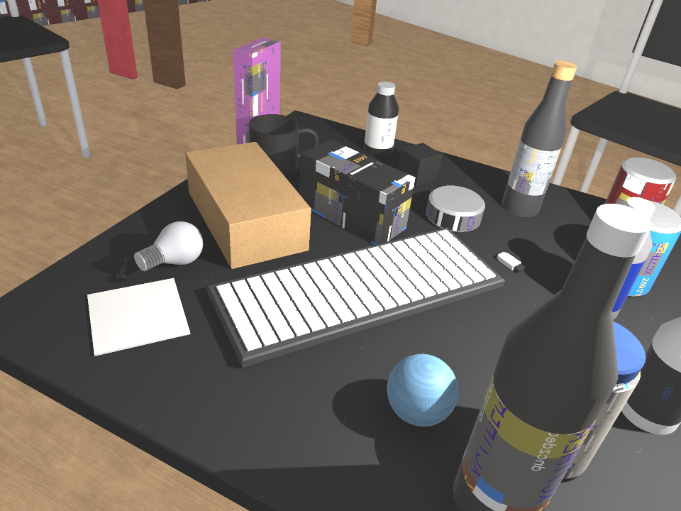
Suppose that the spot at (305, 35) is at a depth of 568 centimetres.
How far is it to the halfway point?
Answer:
284 centimetres
